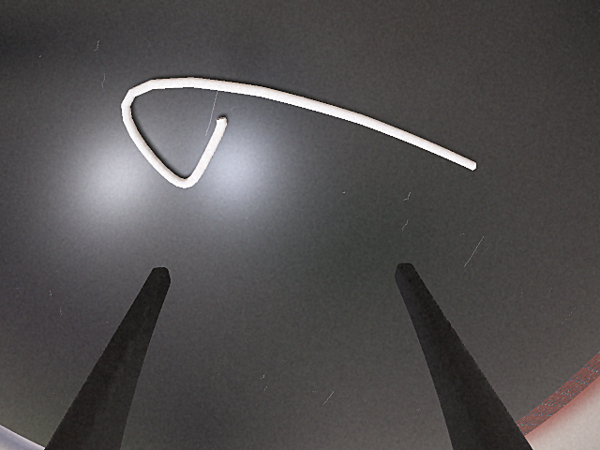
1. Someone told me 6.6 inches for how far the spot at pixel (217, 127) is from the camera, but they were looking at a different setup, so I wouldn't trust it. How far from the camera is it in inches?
approx. 7.7 inches
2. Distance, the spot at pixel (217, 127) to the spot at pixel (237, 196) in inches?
approx. 2 inches
